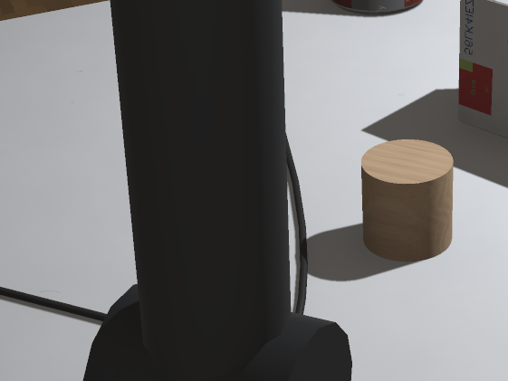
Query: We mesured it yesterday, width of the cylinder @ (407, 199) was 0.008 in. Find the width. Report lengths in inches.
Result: About 1.8 in, going by the photo. Is 0.008 in a typo?
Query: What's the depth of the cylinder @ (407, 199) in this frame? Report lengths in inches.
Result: Maybe 26.7 in.
